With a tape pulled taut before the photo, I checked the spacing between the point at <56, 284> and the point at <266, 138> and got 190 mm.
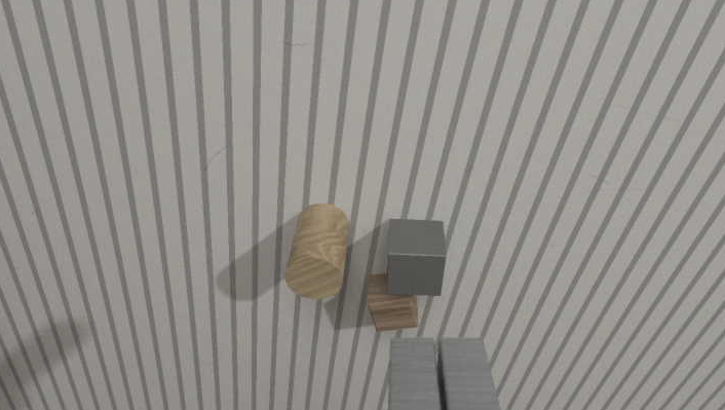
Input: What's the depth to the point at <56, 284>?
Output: 362 mm
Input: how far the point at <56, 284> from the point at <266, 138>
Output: 190 mm
